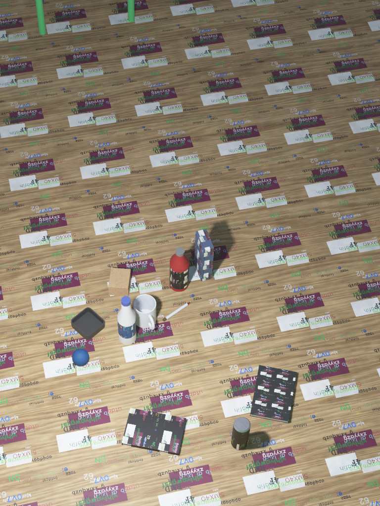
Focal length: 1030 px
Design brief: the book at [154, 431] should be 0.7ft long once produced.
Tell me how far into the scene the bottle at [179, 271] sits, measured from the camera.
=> 11.5ft
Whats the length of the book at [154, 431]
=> 0.6ft
